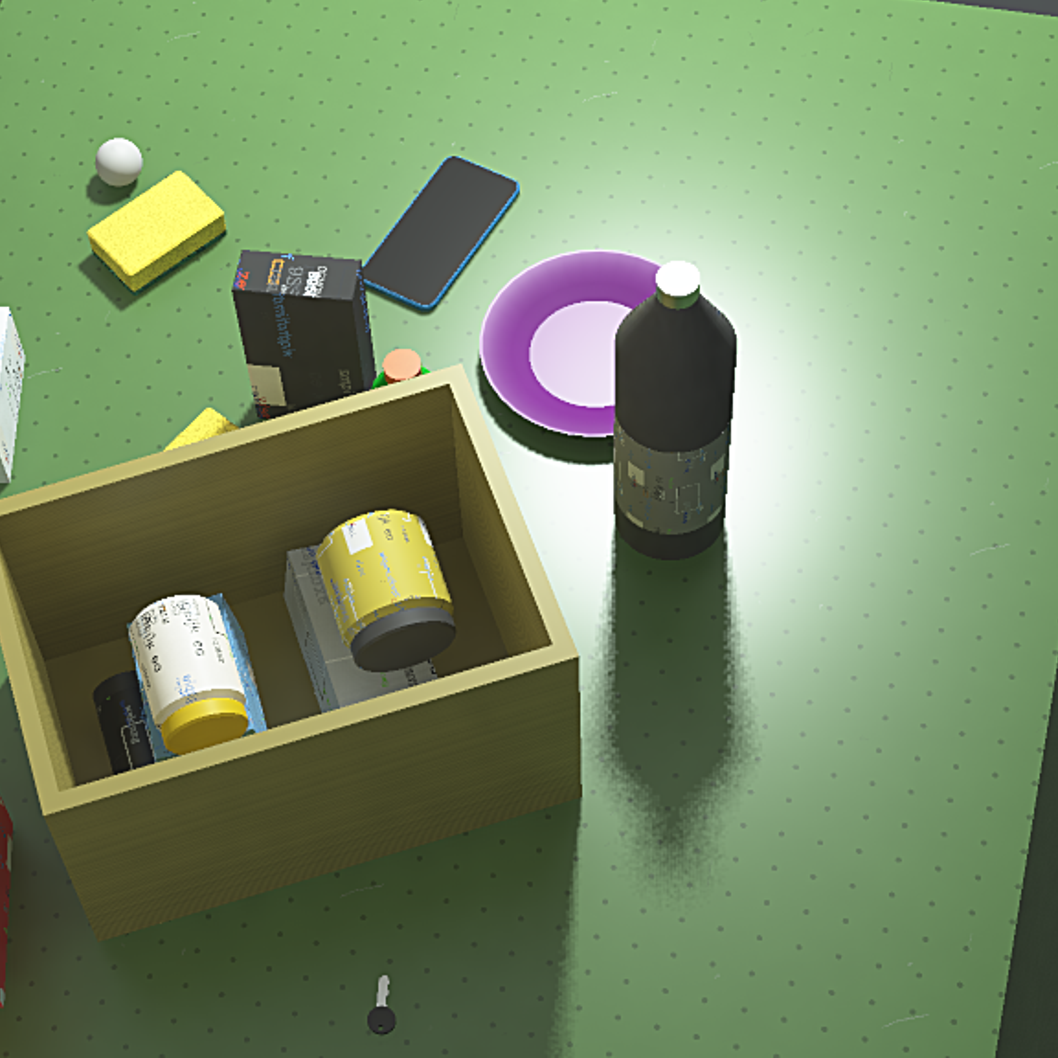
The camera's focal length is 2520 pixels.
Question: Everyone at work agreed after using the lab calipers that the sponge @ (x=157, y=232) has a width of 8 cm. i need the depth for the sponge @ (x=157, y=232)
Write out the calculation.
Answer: Physical size ≈ 8.0 cm (as stated)
Endpoints: (135, 199), (180, 266)
Size in the image = sqrt((180 - 135)^2 + (266 - 199)^2) = 81 px
Distance from the camera = focal length * physical size / size in the image = 2520 * 8.0 / 81 = 248.9 cm
